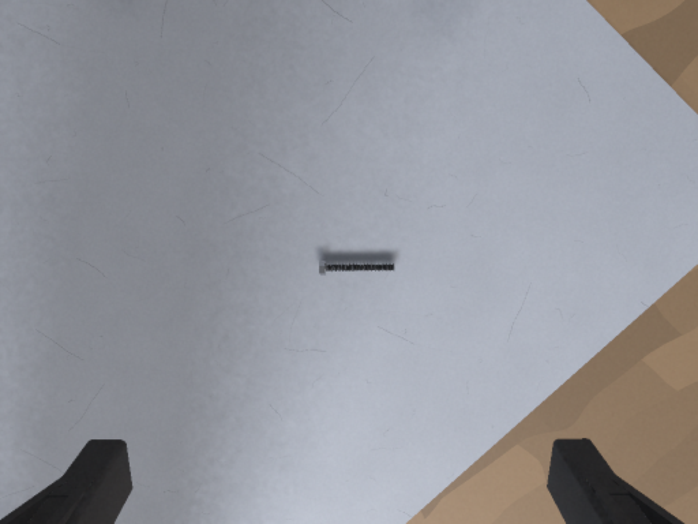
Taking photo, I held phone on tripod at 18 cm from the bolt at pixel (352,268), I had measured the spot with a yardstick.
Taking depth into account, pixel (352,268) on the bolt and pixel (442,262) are 3.1 cm apart.
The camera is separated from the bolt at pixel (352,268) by 18 cm.
